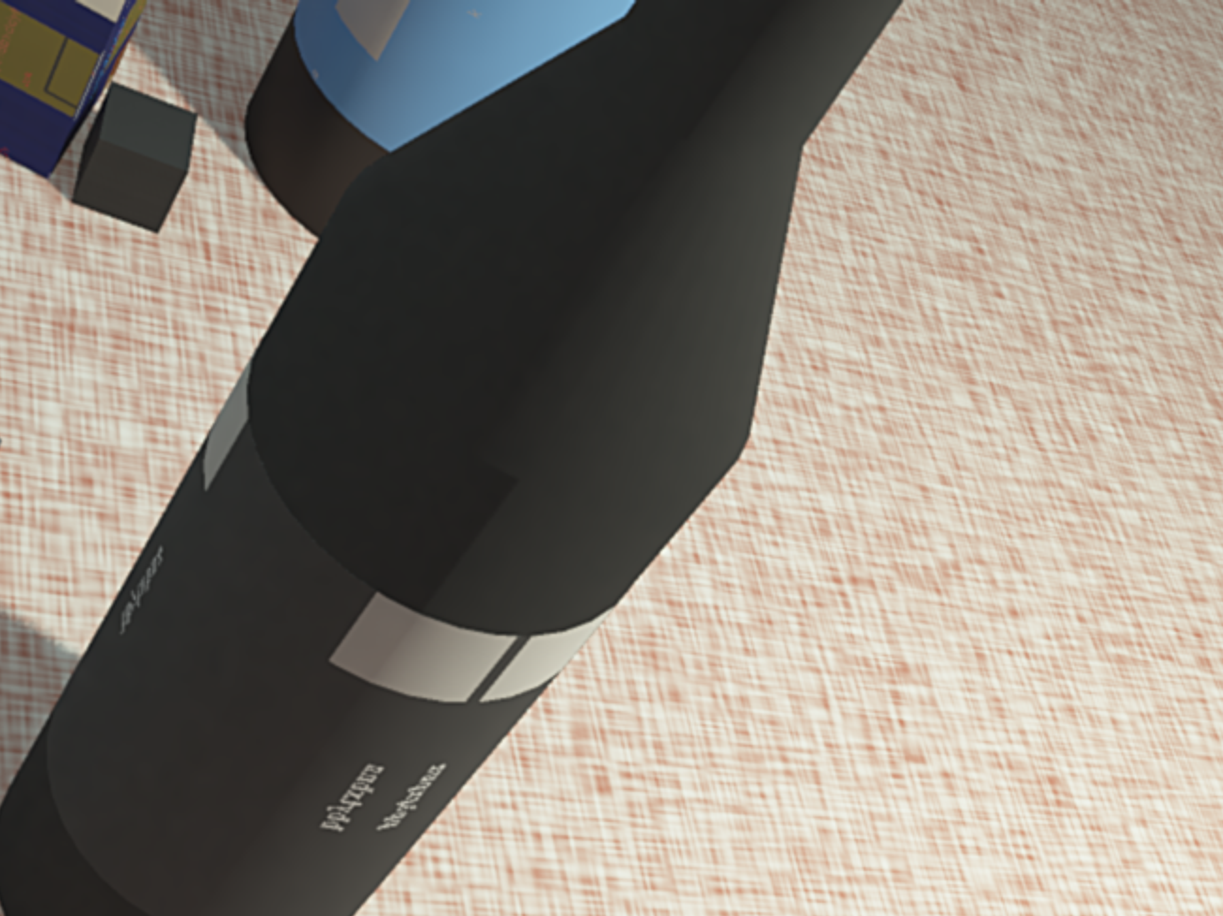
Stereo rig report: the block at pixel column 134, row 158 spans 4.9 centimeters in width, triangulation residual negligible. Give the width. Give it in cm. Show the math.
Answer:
True size ~ 4.9 cm (your figure)
No estimate is needed, so the answer is 4.9 cm.
